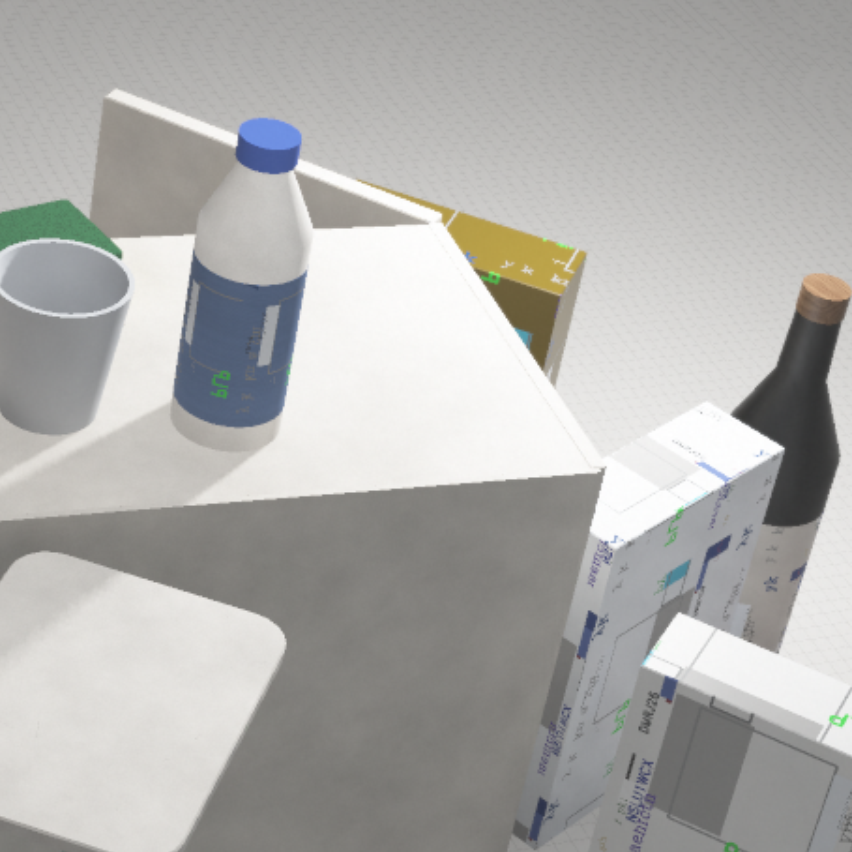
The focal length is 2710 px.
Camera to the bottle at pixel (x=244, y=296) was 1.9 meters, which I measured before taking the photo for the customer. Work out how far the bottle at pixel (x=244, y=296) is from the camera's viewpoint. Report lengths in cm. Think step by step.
Distance = 190.0 cm (your figure)
Answer: 190.0 cm
